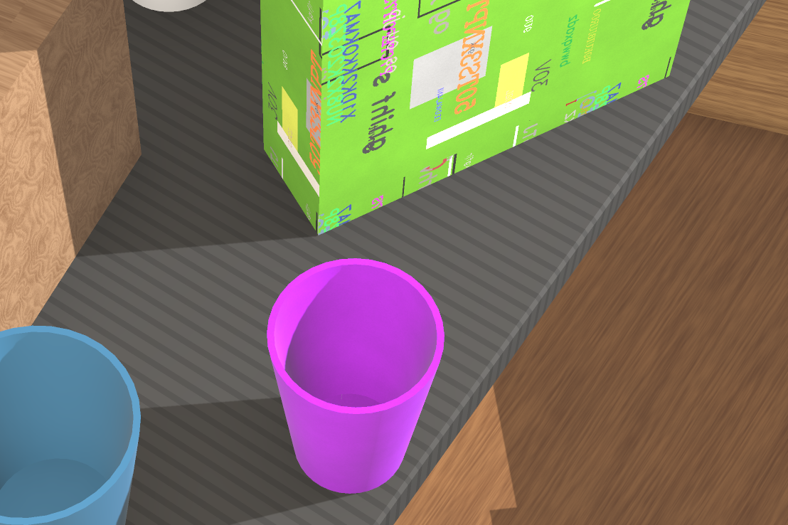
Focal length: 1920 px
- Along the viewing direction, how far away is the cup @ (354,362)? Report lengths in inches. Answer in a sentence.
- I'd say 34.3 inches.
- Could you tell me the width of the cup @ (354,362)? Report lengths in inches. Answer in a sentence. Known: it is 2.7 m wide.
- Roughly 2.7 inches. The 2.7 m figure must have the wrong number or unit.
